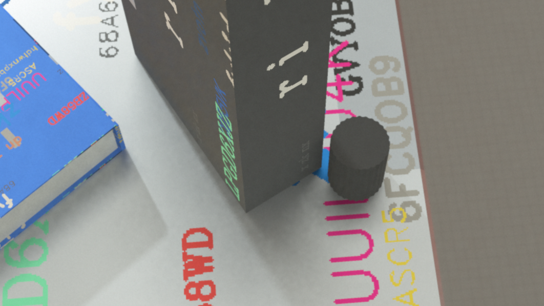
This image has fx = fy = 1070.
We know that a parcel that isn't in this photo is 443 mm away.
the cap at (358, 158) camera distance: 405 mm
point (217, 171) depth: 436 mm
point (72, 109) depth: 425 mm
